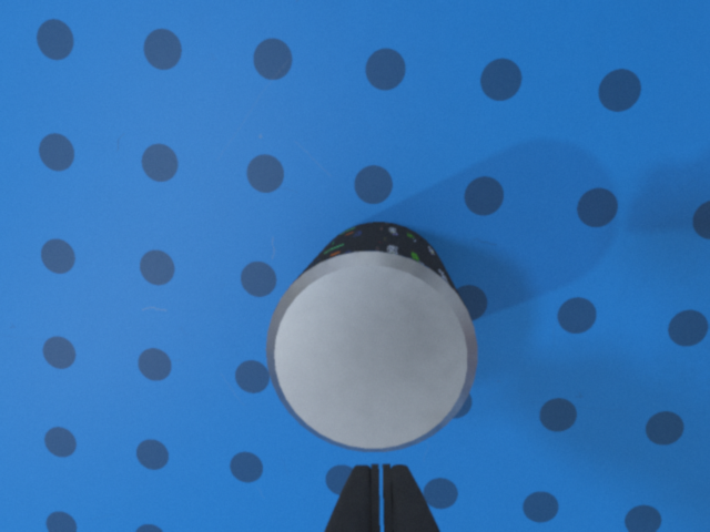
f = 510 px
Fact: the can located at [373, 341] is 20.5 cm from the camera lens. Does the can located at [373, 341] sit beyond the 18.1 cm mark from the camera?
Yes.

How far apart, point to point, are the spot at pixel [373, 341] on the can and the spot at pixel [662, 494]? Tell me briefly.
It comes to 27.6 cm.

